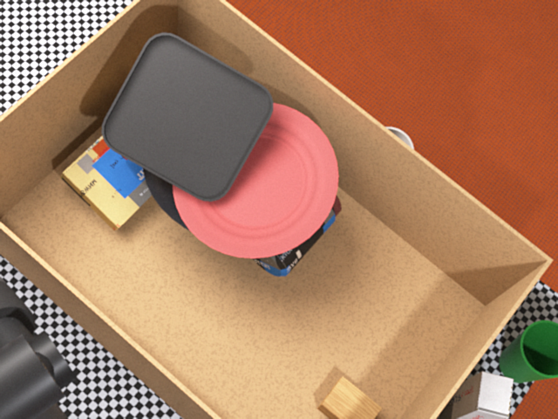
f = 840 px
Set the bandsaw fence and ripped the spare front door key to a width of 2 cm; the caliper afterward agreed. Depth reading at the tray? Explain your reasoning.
Actual span ≈ 17.9 cm
Opposite edges: (124, 81), (250, 152)
Span in the image = sqrt((250 - 124)^2 + (152 - 81)^2) = 145 px
Depth = focal length * actual span / span in the image = 840 * 17.9 / 145 = 103.7 cm
